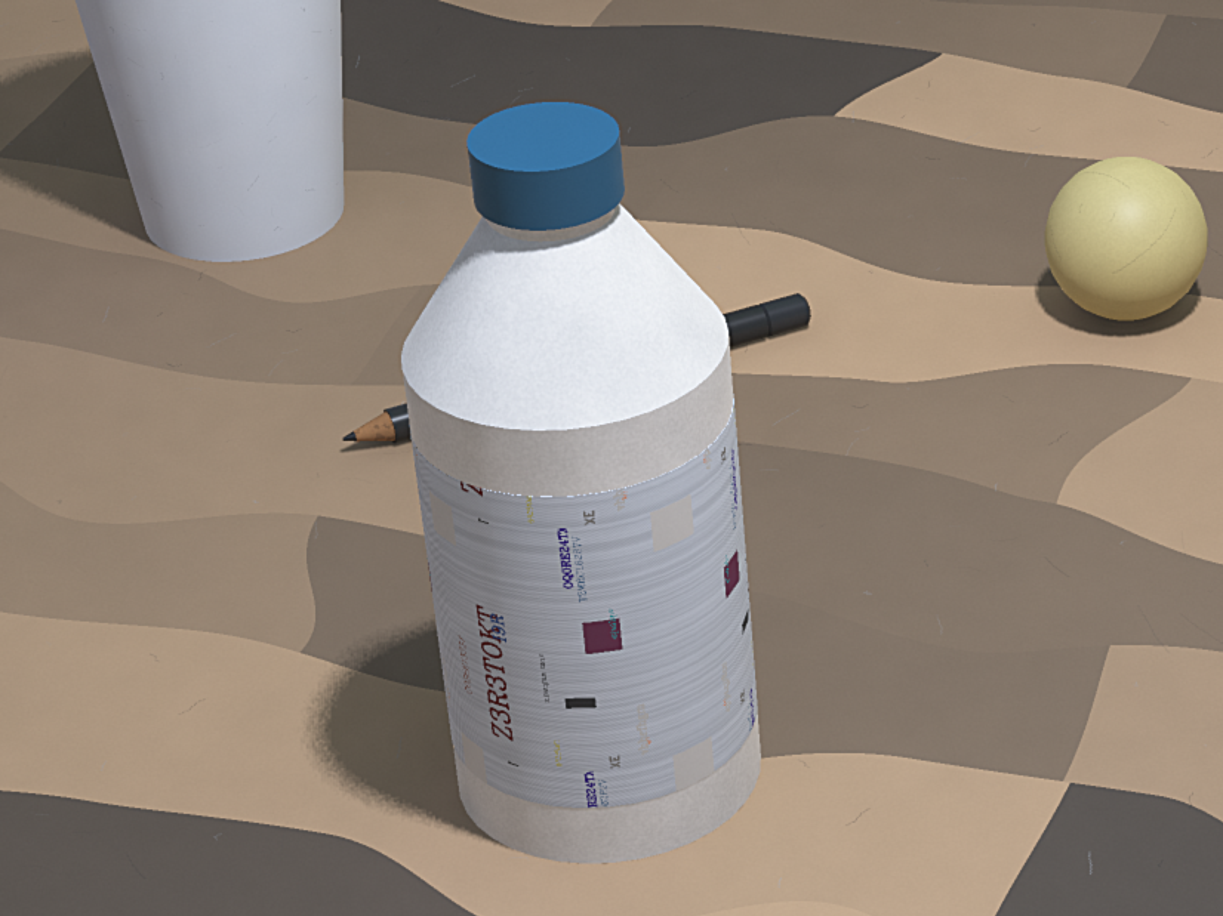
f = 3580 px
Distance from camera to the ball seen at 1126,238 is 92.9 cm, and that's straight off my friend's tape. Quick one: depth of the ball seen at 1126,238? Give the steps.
Depth = 92.9 cm, as given
No estimate is needed, so the answer is 92.9 cm.
